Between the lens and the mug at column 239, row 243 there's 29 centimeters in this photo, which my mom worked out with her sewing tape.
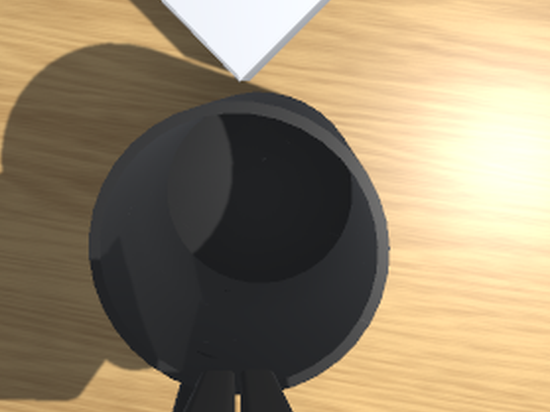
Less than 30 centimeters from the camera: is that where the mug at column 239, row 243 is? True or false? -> true
